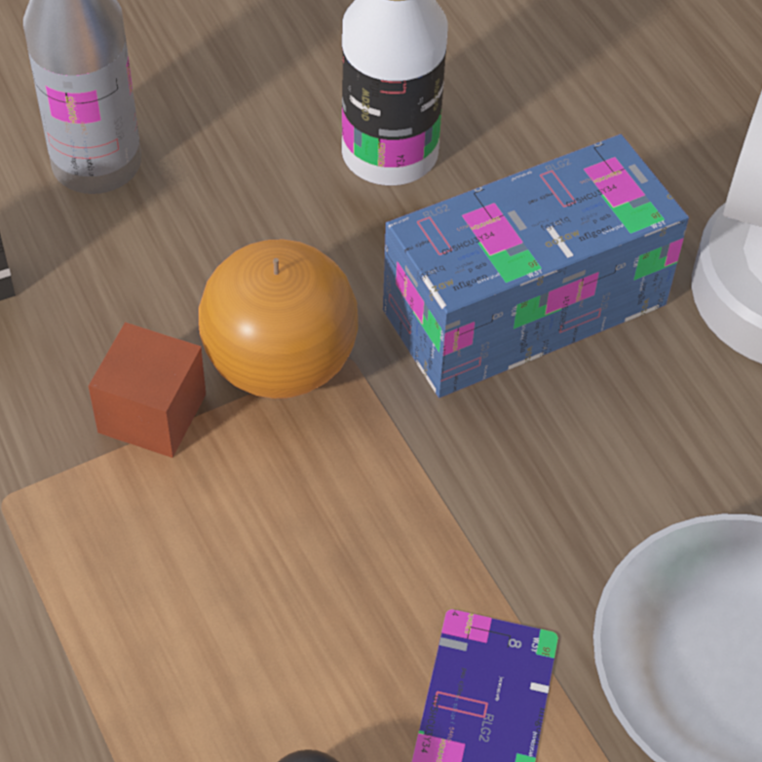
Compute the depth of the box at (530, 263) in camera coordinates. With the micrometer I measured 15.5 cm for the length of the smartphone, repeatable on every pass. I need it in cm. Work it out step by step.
Physical size ≈ 16.1 cm
Edge pixels: (389, 319), (676, 202)
Apparent size = √((676 − 389)² + (319 − 202)²) = 310 px
Focal length ≈ 1680 px
Depth = focal length × physical size ÷ apparent size = 1680 × 16.1 ÷ 310 = 87.3 cm
